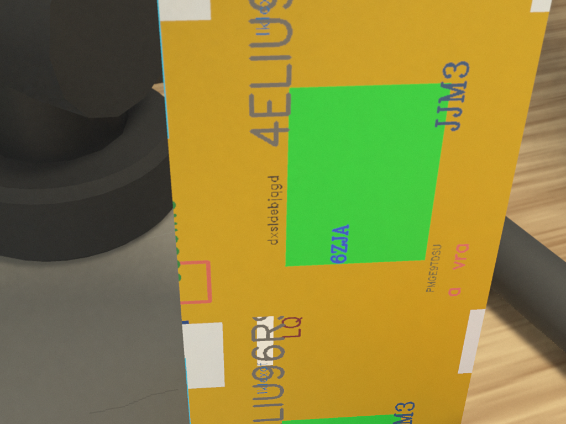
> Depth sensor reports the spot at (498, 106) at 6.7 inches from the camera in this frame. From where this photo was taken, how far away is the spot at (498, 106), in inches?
6.7 inches
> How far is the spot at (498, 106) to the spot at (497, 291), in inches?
About 6.6 inches
